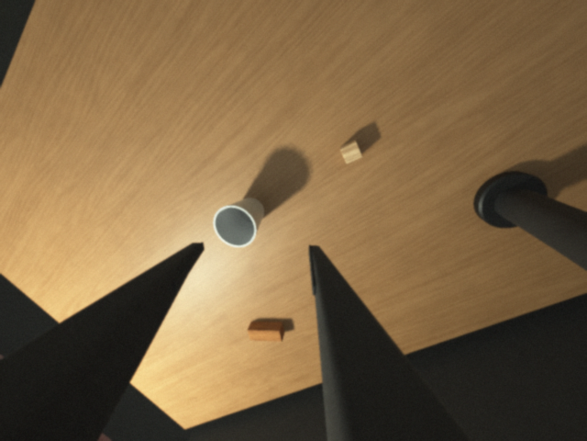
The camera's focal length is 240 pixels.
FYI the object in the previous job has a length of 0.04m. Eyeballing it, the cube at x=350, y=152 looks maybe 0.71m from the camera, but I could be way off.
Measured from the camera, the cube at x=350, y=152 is 0.38m away.
